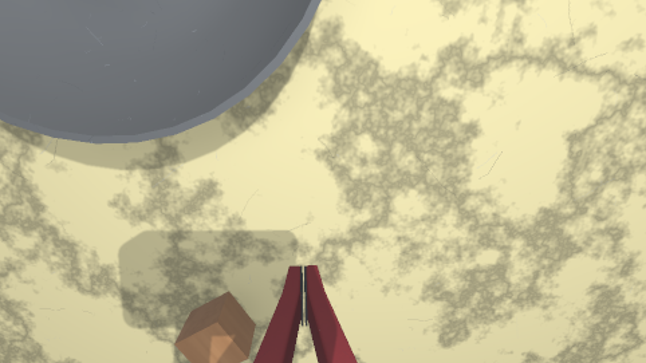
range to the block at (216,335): 16.2 centimeters.
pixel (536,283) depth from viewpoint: 19.6 centimeters.
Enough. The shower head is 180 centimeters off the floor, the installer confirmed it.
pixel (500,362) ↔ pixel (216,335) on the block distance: 18.4 centimeters.
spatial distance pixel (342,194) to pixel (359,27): 8.2 centimeters.
